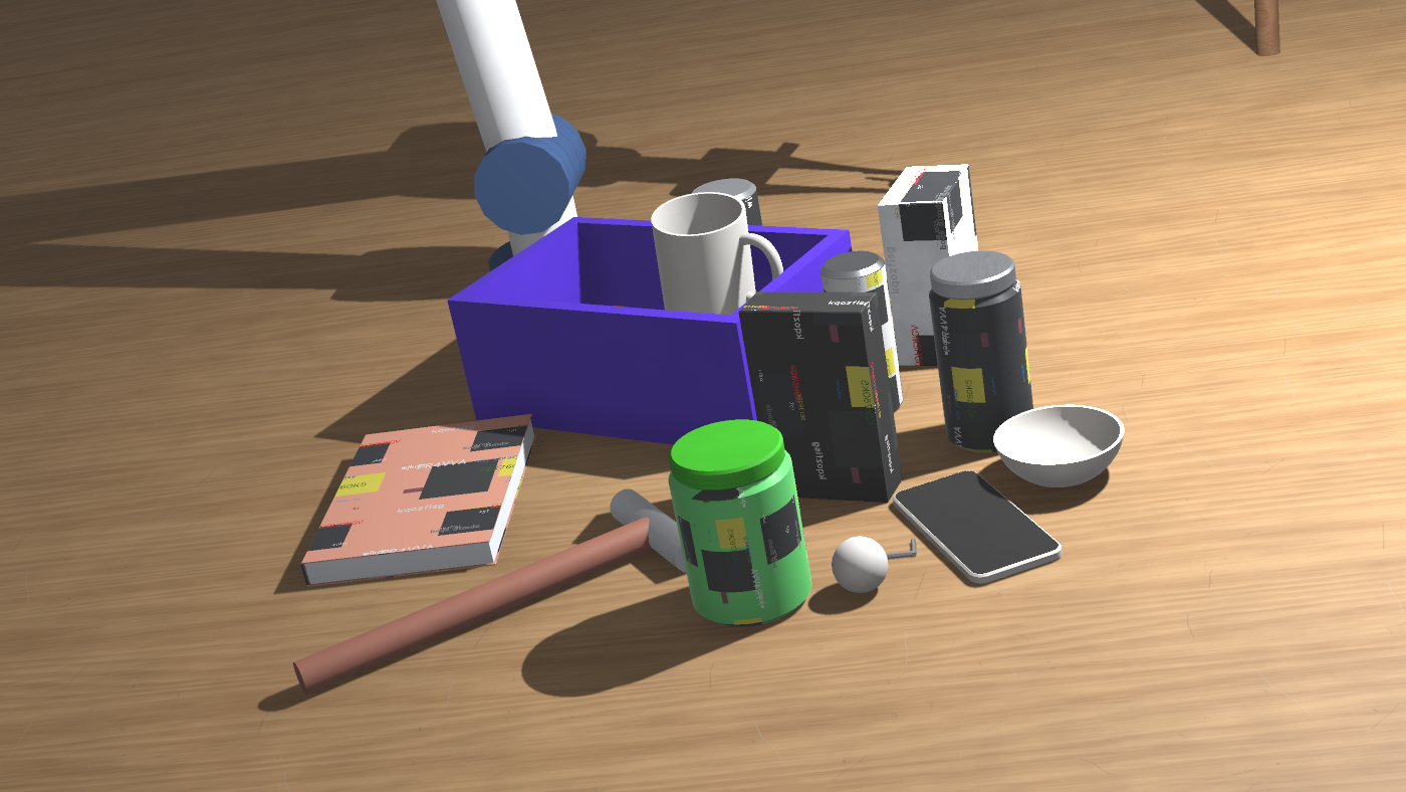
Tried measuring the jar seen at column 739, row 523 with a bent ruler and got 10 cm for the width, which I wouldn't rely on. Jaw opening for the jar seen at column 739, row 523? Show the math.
Distance from the camera ≈ 128.8 cm
Opposite edges: (679, 535), (800, 511)
Span in the image = √((800 − 679)² + (535 − 511)²) = 123 px
Focal length ≈ 1860 px
Real span = distance from the camera × span in the image ÷ focal length = 128.8 × 123 ÷ 1860 = 8.5 cm
